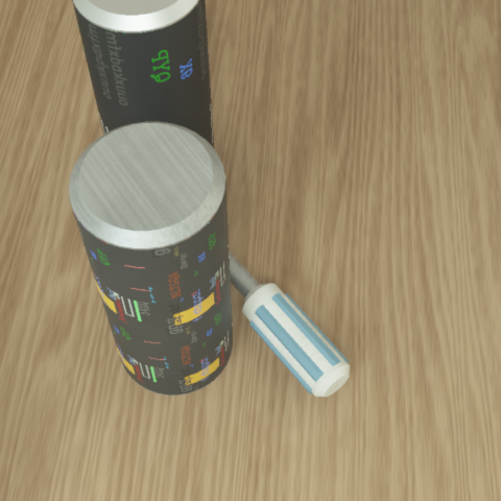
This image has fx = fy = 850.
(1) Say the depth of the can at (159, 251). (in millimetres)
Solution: ~275 mm
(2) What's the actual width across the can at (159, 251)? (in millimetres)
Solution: ~51 mm
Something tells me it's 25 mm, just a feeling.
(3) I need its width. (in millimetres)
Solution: ~51 mm
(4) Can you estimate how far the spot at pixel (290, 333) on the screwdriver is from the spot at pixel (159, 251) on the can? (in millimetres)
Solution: ~119 mm
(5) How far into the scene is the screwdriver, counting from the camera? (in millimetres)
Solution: ~378 mm
